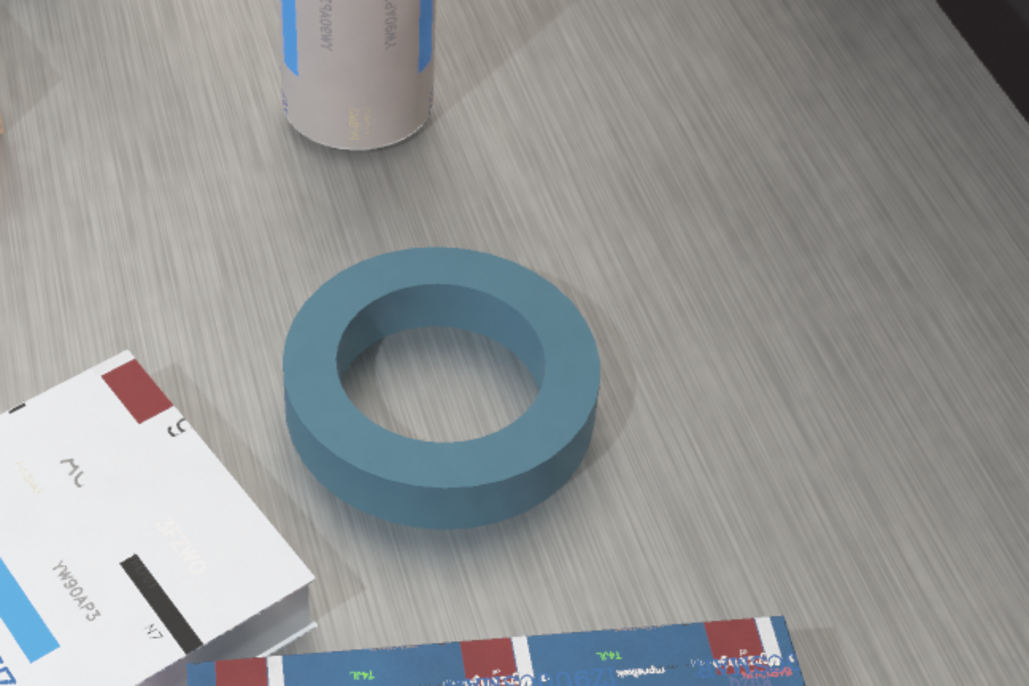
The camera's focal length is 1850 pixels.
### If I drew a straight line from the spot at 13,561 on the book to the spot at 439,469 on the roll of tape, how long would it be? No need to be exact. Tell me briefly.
My estimate is 15 centimetres.

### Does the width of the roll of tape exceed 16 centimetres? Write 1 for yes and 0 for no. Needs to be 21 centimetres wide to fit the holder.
0

